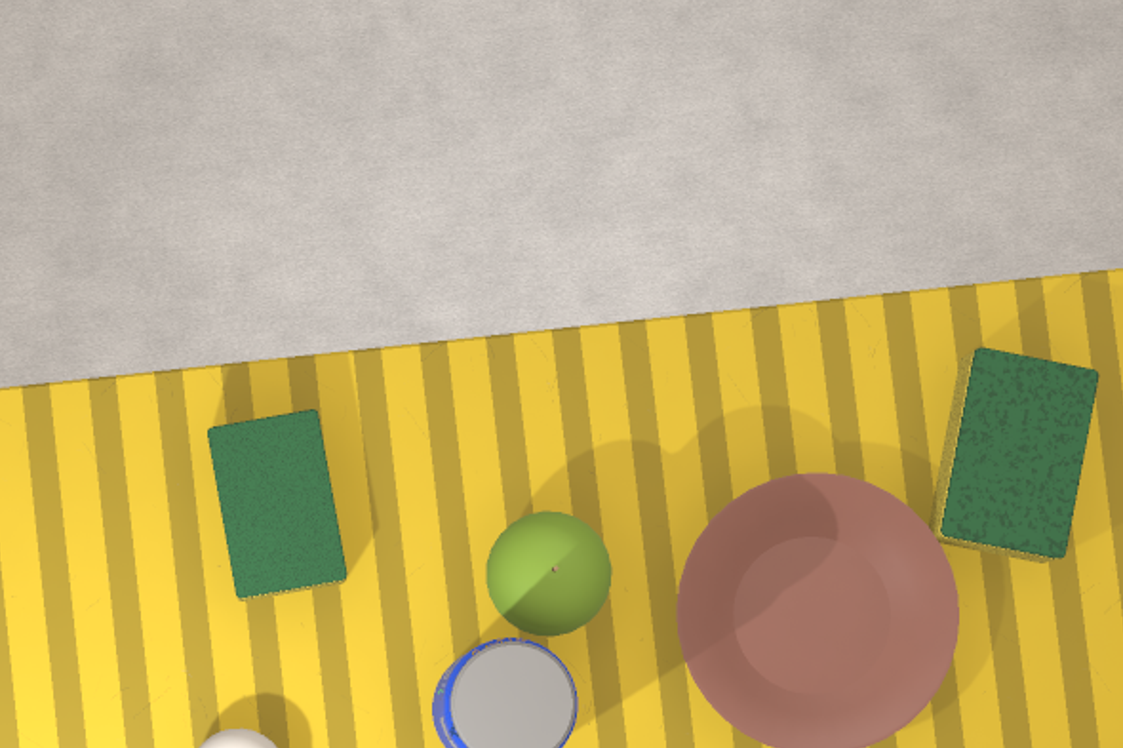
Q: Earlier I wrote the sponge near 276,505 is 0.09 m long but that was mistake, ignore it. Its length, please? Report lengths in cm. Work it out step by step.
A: Distance ~ 155.3 cm
Opposite edges: (262, 420), (292, 590)
Size in pixels = sqrt((292 - 262)**2 + (590 - 420)**2) = 173 px
Focal length ~ 2720 px
Actual size = distance * size in pixels / focal length = 155.3 * 173 / 2720 = 9.9 cm
